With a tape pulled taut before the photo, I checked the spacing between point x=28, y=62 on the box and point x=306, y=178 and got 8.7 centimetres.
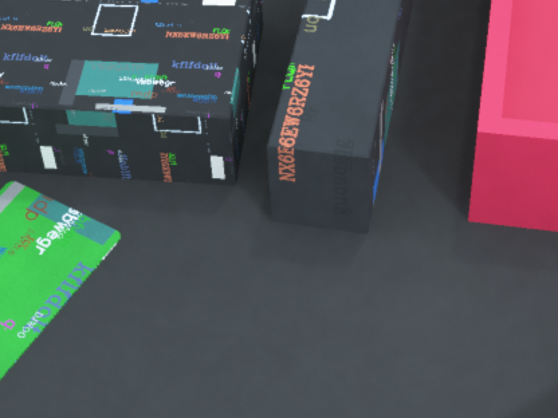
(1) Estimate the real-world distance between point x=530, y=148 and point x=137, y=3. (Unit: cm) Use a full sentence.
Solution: In the real scene, point x=530, y=148 and point x=137, y=3 are separated by 12.2 centimetres, point to point.
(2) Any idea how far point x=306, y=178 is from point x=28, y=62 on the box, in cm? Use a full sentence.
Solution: A straight line from point x=28, y=62 on the box to point x=306, y=178 would be 8.7 centimetres long.
